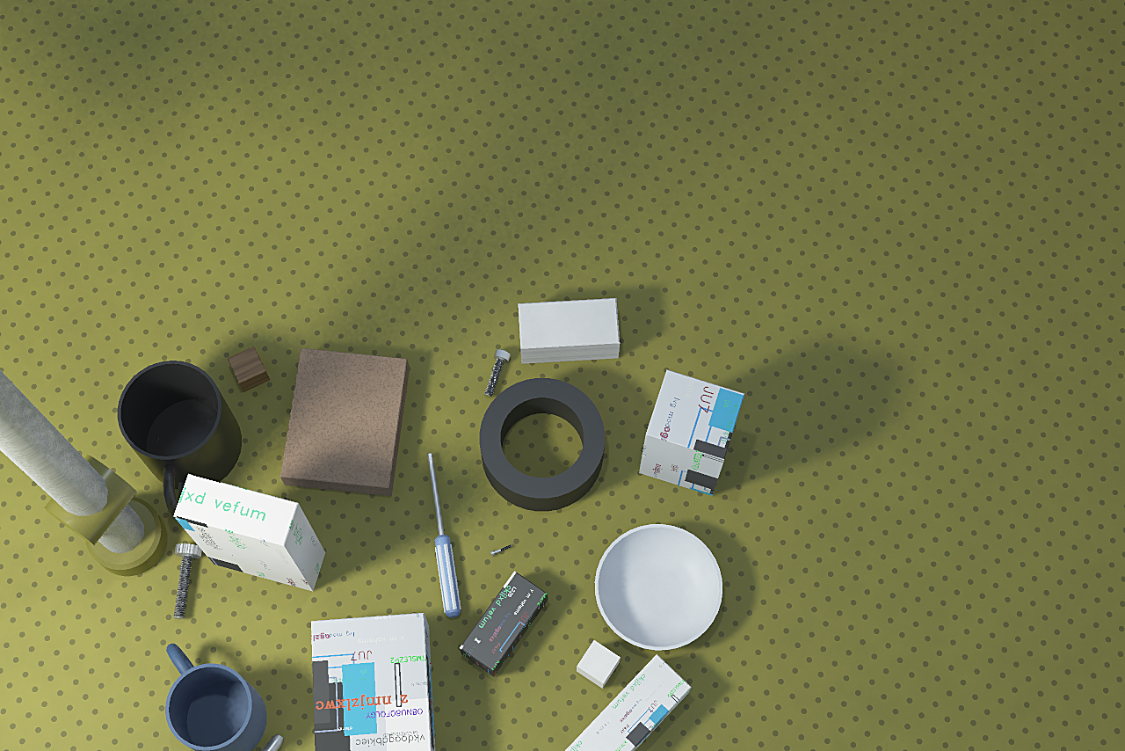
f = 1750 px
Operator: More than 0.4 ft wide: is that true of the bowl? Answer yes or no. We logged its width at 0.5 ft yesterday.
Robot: yes
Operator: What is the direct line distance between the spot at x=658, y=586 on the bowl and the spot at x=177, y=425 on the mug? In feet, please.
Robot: 2.1
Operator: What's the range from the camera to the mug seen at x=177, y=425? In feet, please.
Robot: 7.2
